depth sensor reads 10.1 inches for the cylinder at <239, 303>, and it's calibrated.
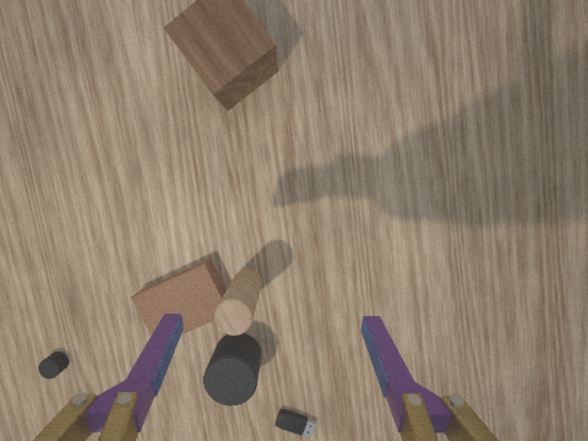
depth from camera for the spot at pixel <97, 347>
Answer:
The depth is 13.9 inches.
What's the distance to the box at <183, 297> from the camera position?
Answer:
12.7 inches from the camera.
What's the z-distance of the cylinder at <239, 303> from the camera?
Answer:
You said it's 10.1 inches.
